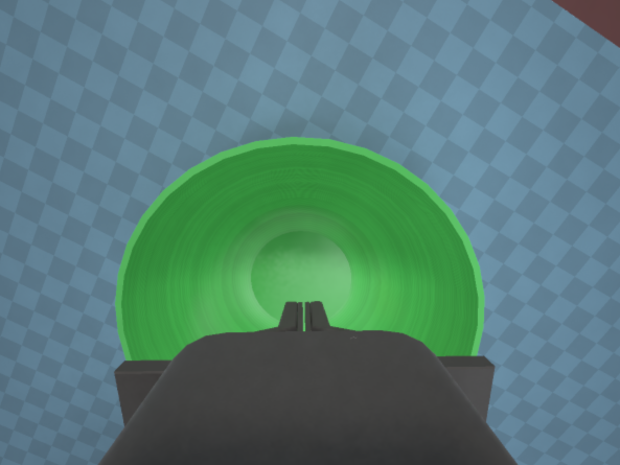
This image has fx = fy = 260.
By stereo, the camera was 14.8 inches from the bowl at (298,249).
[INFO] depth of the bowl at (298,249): 14.8 inches
